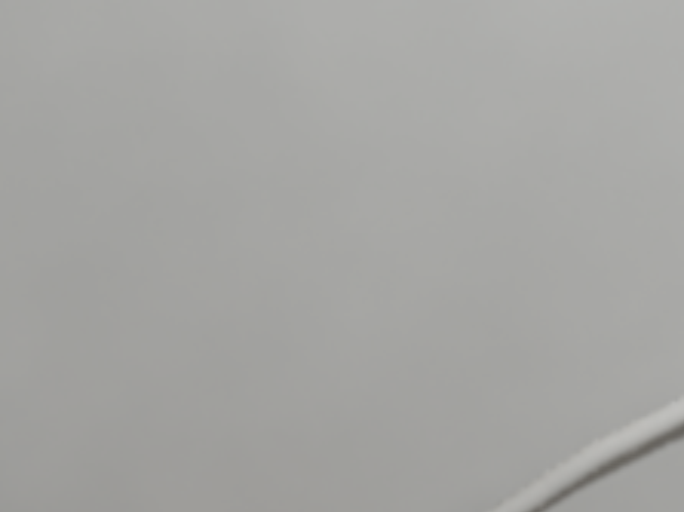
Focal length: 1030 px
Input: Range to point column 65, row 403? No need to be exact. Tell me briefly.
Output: Roughly 19 cm.
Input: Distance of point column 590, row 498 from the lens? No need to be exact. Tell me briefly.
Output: Looks like 21 cm.
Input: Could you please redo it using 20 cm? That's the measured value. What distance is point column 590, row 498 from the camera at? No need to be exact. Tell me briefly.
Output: It's 20 cm away.
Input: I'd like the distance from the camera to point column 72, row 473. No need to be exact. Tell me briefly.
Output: It's 18 cm away.
